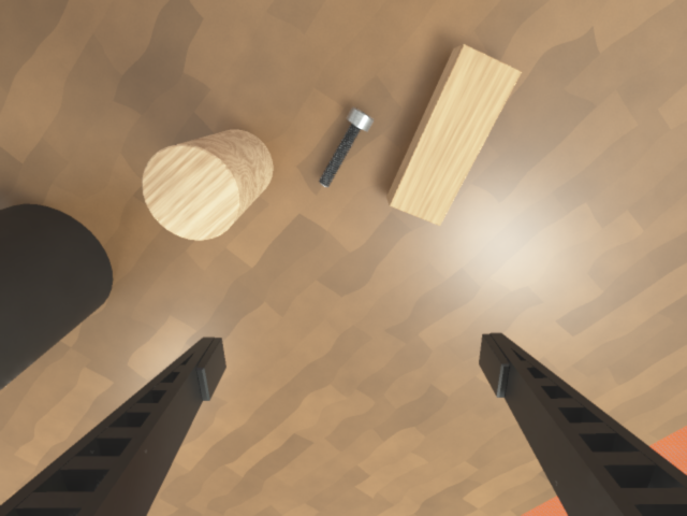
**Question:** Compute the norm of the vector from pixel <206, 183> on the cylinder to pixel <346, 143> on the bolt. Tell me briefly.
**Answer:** Straight line: 9.2 cm.

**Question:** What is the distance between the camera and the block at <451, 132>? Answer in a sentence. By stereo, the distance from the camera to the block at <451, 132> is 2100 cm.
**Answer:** Roughly 20.7 cm. The 2100 cm figure must have the wrong number or unit.

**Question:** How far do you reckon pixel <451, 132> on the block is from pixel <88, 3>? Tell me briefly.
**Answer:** Approximately 21.4 cm.

